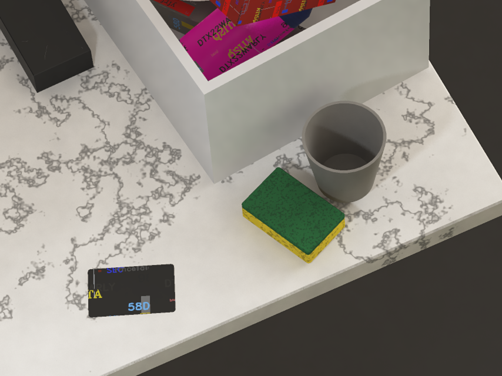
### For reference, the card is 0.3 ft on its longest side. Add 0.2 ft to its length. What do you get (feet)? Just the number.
0.5

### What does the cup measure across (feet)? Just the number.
0.3

